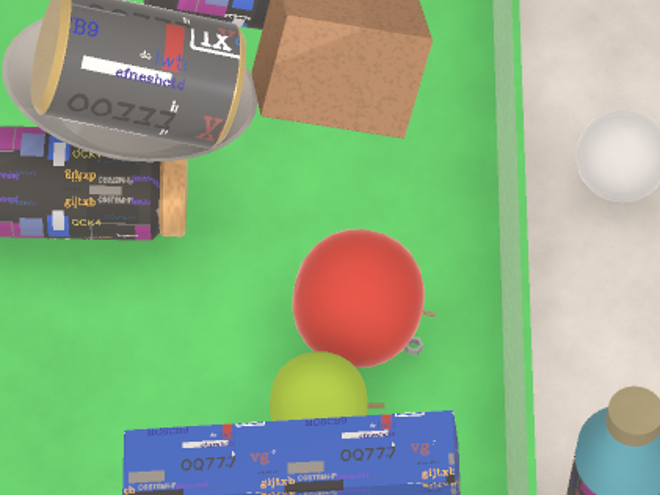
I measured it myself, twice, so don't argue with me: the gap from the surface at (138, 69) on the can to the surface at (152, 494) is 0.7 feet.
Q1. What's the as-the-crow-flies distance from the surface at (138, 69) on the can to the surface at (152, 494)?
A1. 0.7 feet

